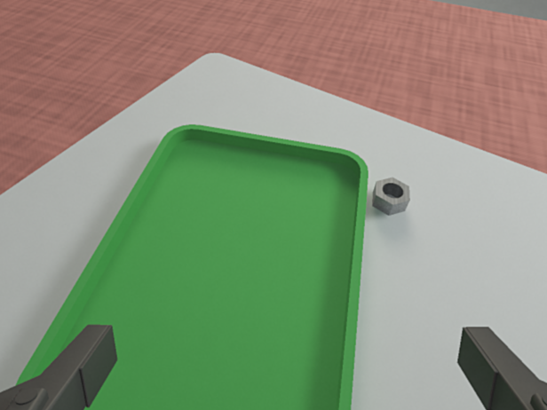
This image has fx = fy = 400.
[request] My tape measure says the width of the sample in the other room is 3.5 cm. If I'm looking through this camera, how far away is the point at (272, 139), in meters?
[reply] 0.251
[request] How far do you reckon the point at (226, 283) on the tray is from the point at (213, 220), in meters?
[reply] 0.04
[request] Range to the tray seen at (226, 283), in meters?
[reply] 0.194
